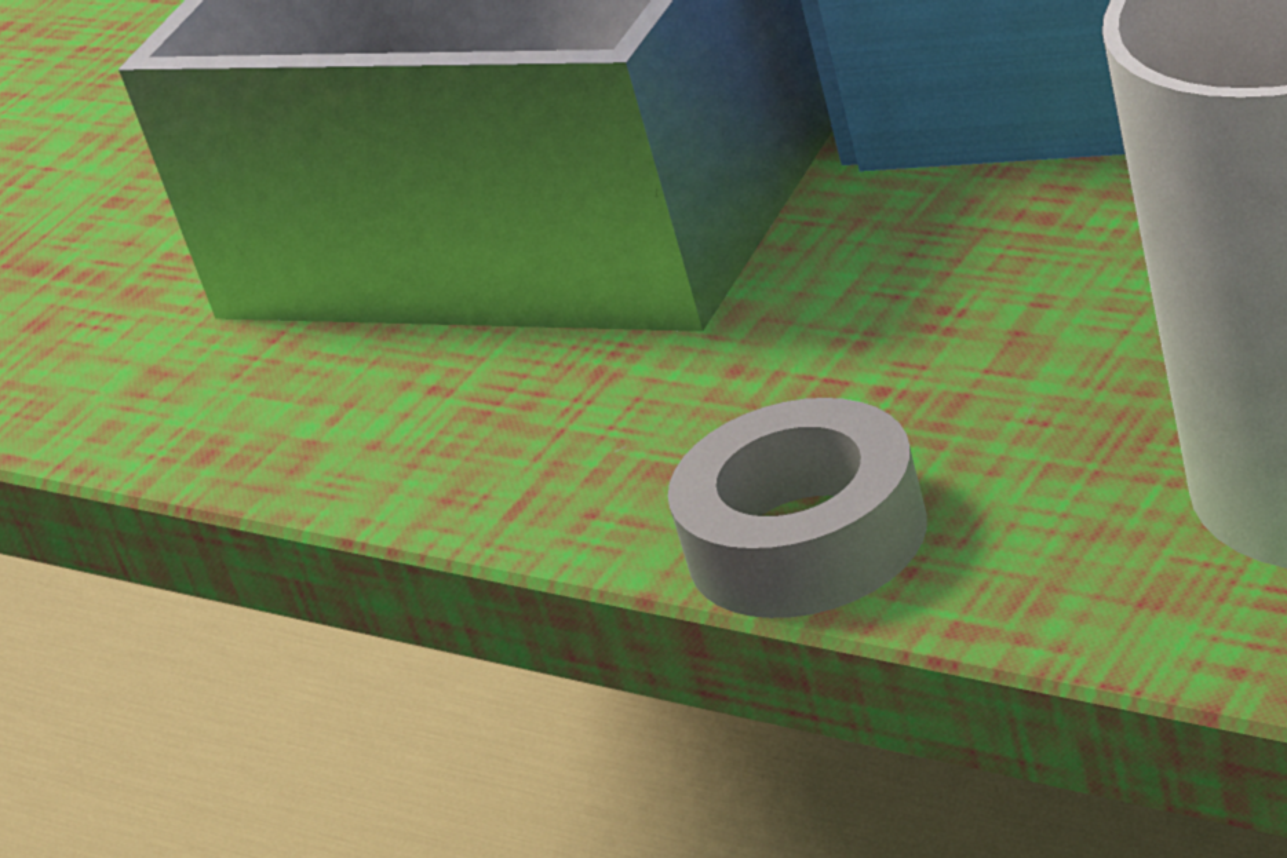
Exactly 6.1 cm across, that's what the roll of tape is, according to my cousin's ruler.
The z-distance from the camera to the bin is 91.2 cm.
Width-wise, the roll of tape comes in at 6.1 cm.
